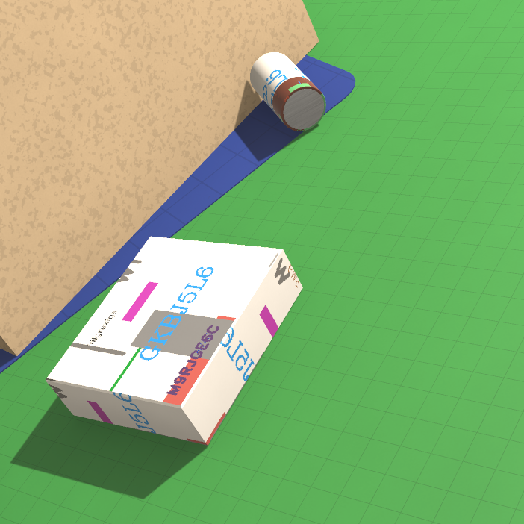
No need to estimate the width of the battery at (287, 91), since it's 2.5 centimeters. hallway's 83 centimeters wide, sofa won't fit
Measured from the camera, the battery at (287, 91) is 58.4 centimeters away.
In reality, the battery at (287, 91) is 2.5 centimeters wide.
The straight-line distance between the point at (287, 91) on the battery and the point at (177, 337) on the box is 17.3 centimeters.
